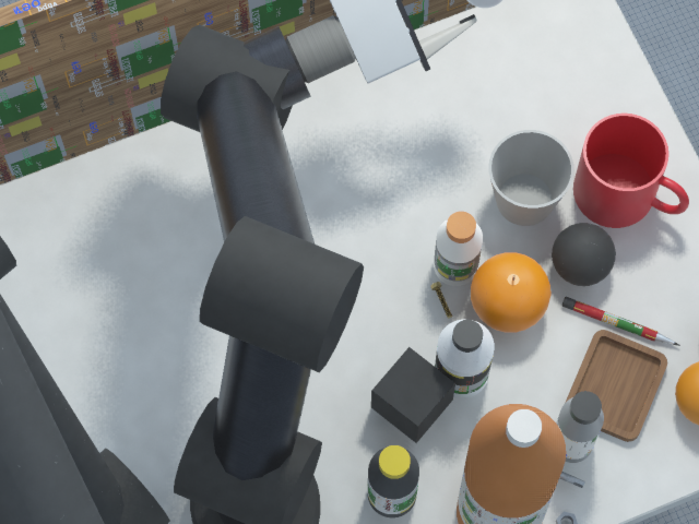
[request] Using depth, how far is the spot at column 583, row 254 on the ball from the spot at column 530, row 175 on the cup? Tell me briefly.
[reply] It's about 0.5 feet.
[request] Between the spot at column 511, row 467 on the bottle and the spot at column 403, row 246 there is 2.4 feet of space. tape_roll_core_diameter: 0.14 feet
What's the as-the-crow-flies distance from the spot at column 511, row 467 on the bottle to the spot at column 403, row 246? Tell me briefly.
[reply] The stated value is 2.4 feet.
